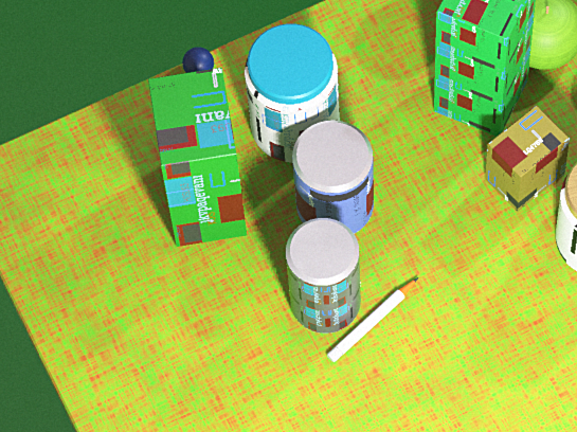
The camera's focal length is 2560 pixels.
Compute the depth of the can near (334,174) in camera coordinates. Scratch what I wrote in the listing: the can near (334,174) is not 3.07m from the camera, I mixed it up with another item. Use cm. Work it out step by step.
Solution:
True size ≈ 7.2 cm
Opposite edges: (294, 177), (373, 177)
Size in pixels = 373 - 294 = 79 px
Depth = focal length · true size / size in pixels = 2560 · 7.2 / 79 = 233.3 cm
